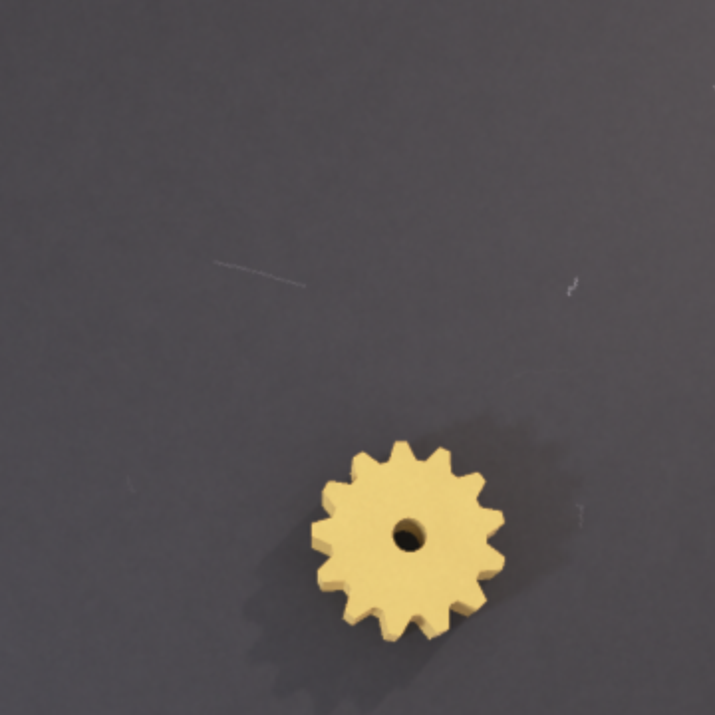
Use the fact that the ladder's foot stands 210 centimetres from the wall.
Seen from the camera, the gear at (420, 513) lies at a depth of 18.6 centimetres.
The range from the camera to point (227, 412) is 20.7 centimetres.
